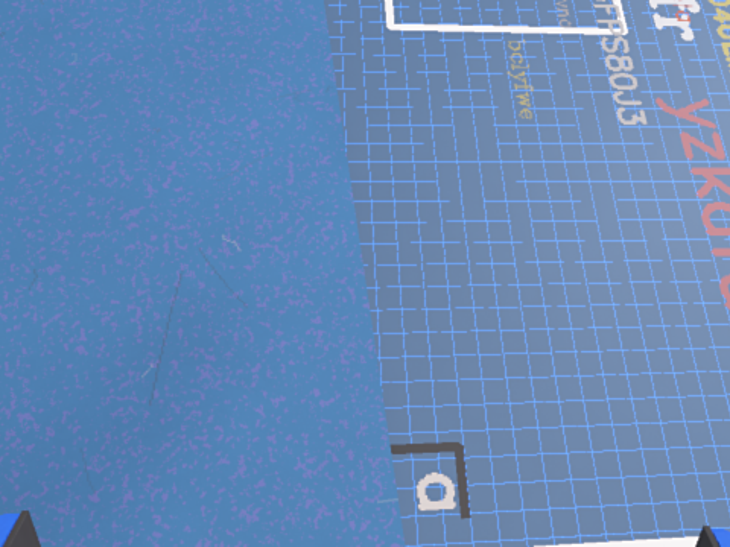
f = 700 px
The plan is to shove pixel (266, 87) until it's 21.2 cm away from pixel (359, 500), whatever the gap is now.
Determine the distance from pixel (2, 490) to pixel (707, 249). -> 27.6 cm
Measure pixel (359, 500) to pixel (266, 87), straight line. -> 17.3 cm
